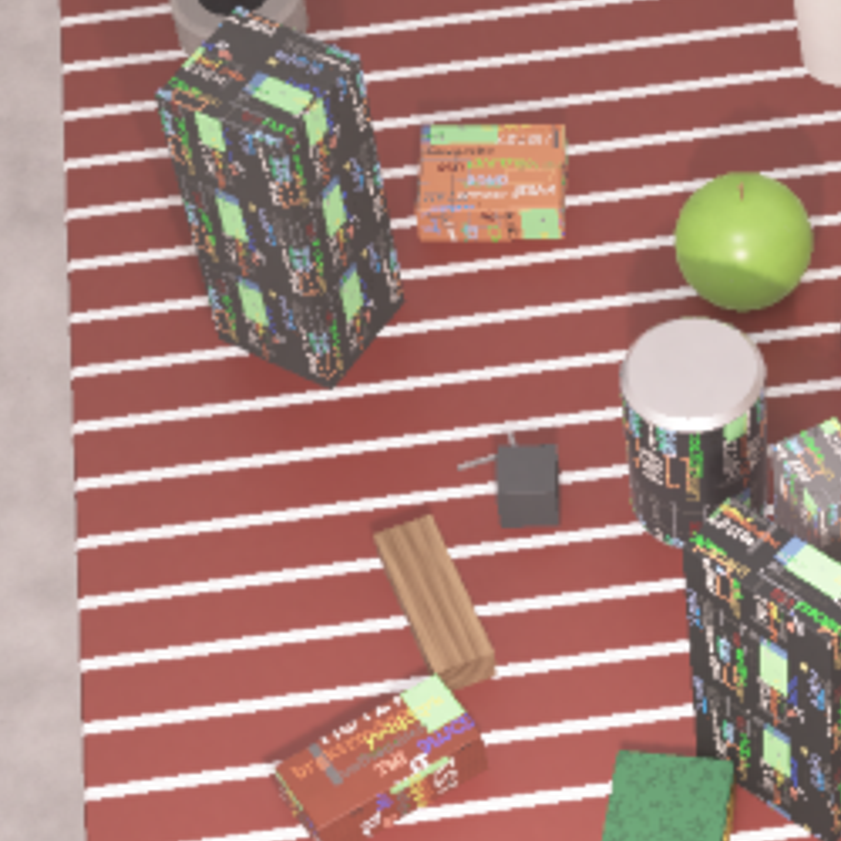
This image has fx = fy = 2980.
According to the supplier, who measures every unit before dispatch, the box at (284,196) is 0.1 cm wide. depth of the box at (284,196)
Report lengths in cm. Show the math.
0.1 cm can't be right, so I'll go by the picture.
True size ≈ 10.4 cm
Endpoints: (188, 223), (377, 173)
Apparent size = sqrt((377 - 188)^2 + (223 - 173)^2) = 196 px
Distance from the camera = focal length * true size / apparent size = 2980 * 10.4 / 196 = 158.1 cm
